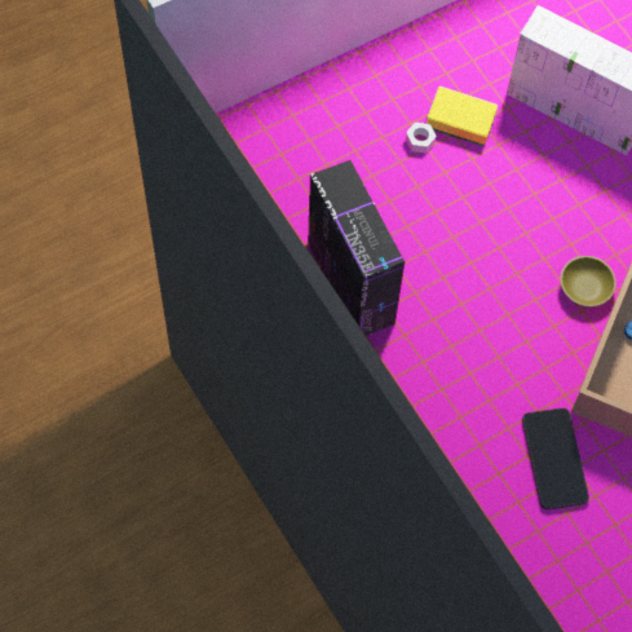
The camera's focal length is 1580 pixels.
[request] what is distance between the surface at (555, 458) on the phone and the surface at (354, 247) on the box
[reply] 0.41 metres.
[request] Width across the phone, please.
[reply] 0.07 metres.
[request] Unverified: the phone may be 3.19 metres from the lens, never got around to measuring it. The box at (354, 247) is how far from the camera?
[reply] 2.09 metres.
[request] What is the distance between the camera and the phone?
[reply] 2.22 metres.
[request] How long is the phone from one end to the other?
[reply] 0.14 metres.
